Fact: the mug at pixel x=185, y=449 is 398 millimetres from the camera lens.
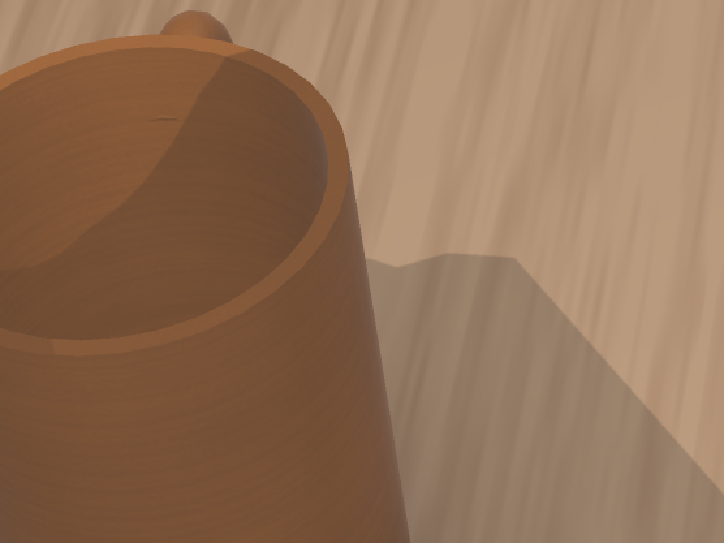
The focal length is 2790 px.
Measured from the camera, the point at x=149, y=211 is 453 millimetres away.
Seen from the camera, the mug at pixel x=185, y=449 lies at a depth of 398 millimetres.
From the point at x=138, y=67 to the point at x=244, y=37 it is 146 millimetres.
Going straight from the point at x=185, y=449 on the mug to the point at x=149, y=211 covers 66 millimetres.
